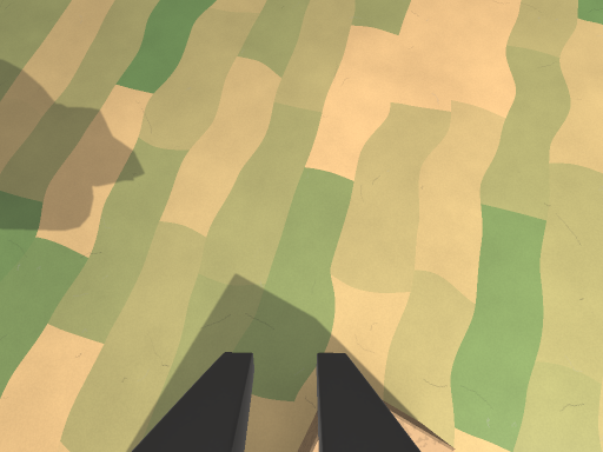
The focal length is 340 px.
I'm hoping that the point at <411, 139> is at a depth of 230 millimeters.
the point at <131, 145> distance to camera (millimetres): 190
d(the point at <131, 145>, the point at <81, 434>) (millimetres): 140
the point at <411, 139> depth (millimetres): 185
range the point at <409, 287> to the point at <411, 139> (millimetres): 80
